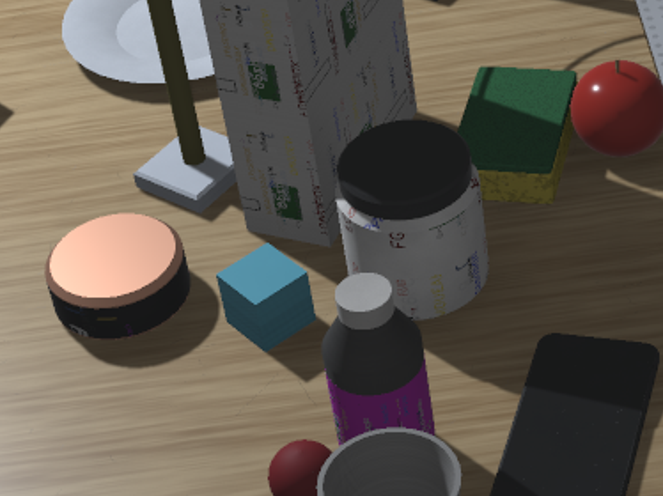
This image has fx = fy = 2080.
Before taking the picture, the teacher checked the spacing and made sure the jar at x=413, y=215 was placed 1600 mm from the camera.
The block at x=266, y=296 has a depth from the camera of 1644 mm.
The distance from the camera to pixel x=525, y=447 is 1543 mm.
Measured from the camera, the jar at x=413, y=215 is 1600 mm away.
